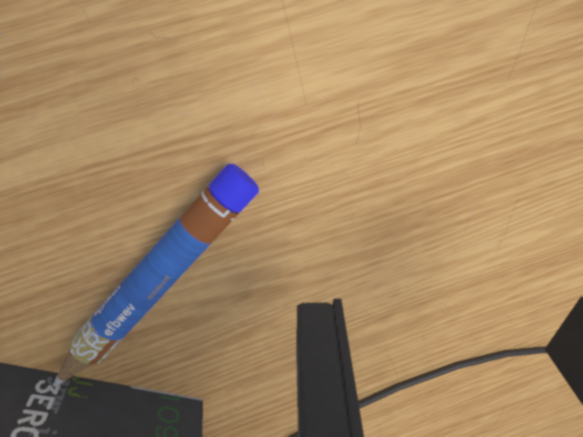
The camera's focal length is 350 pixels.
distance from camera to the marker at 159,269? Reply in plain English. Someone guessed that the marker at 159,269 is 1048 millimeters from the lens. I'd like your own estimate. Its depth is about 115 millimeters.
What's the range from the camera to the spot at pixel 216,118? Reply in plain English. I'd estimate 112 millimeters.
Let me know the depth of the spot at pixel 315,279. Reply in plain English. Roughly 148 millimeters.
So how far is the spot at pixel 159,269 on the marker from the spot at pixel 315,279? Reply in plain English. I get 64 millimeters.
